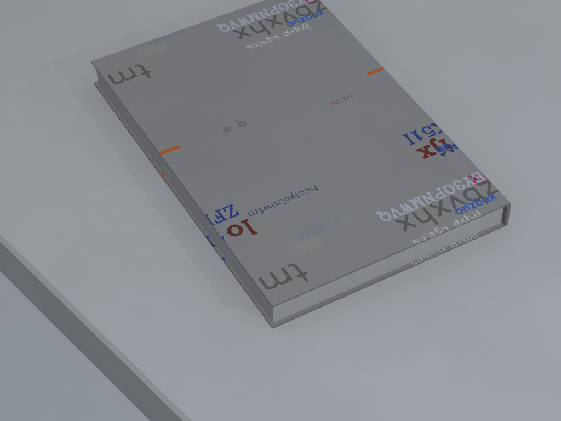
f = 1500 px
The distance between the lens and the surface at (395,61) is 0.779 m.
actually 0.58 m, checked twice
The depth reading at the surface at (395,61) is 0.58 m.
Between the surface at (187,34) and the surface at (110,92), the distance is 0.039 m.
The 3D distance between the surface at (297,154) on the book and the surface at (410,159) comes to 0.04 m.
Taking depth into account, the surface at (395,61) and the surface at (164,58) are 0.09 m apart.
